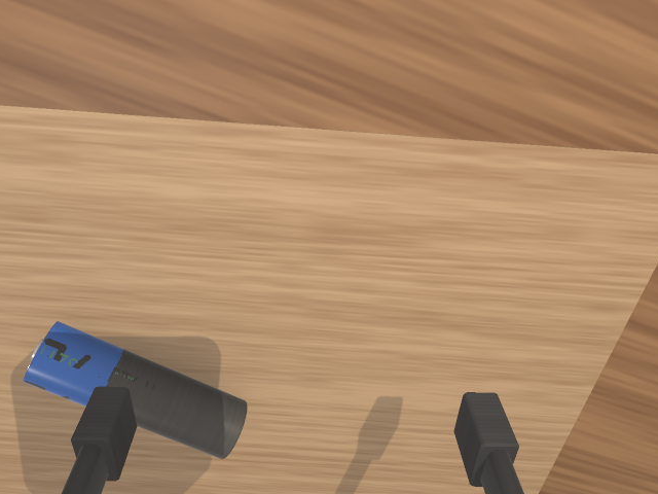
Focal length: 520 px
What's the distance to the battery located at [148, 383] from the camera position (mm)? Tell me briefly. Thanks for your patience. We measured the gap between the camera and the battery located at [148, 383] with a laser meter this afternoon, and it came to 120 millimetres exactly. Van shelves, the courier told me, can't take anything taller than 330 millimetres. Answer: It's 120 millimetres away.
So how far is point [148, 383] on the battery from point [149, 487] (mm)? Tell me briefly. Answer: Straight line: 60 millimetres.
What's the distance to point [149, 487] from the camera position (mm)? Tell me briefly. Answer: The depth is 159 millimetres.
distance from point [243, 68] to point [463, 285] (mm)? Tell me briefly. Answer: It comes to 67 millimetres.
